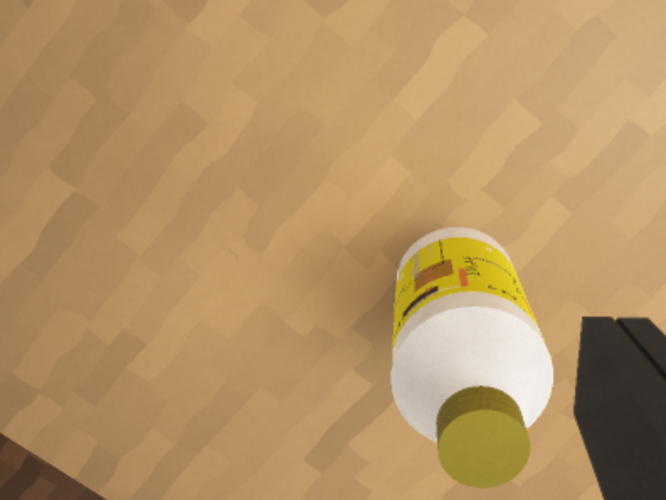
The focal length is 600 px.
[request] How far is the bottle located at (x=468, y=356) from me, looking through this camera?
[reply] About 213 mm.
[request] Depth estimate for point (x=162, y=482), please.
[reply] About 384 mm.
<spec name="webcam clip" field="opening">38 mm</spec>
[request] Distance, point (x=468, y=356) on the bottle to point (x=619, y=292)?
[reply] About 140 mm.
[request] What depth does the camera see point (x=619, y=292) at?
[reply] About 306 mm.
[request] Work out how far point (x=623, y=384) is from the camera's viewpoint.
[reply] About 75 mm.
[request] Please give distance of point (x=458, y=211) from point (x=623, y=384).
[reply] About 231 mm.
